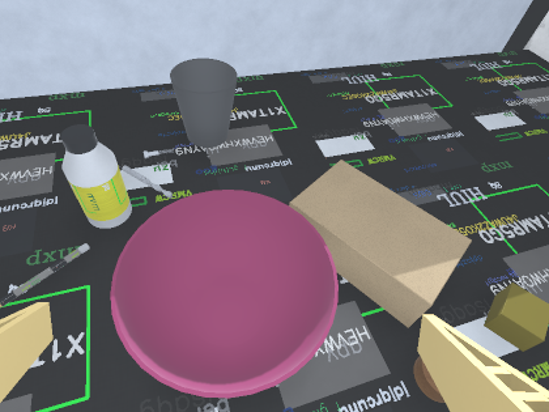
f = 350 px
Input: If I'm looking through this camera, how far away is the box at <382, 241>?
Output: Approximately 366 millimeters.
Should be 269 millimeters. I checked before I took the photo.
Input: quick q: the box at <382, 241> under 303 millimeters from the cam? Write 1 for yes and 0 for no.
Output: 1
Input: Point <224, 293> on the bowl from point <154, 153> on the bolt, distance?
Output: Approximately 173 millimeters.
